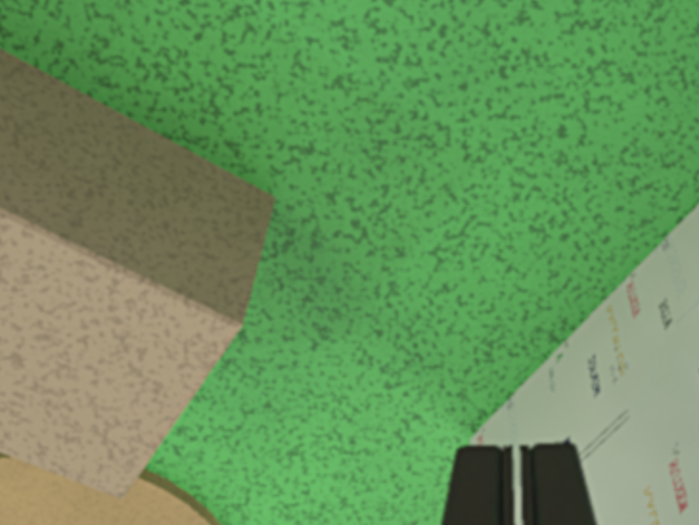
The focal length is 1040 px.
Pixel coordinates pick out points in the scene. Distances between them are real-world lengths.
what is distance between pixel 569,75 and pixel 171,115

Around 85 mm, point to point.

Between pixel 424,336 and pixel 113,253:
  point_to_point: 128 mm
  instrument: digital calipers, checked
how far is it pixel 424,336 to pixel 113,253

128 mm

